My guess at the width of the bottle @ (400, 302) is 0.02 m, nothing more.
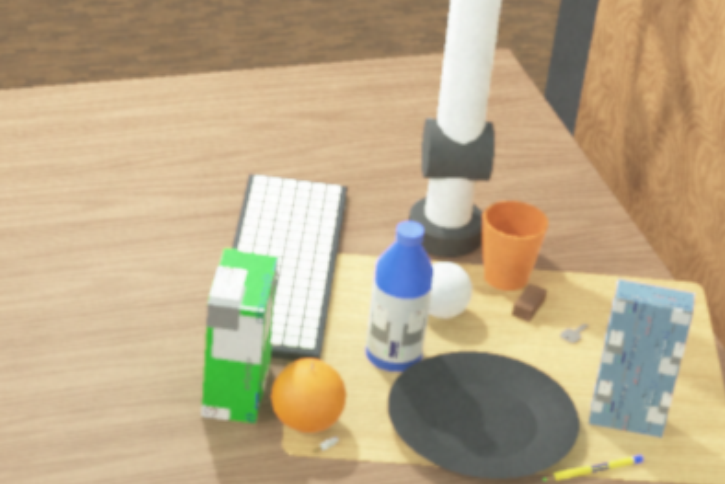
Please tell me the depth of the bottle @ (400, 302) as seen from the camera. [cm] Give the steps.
Actual size ≈ 6.7 cm
Endpoints: (371, 292), (430, 300)
Size in pixels = √((430 − 371)² + (300 − 292)²) = 60 px
Focal length ≈ 1940 px
Distance = focal length × actual size ÷ size in pixels = 1940 × 6.7 ÷ 60 = 216.6 cm
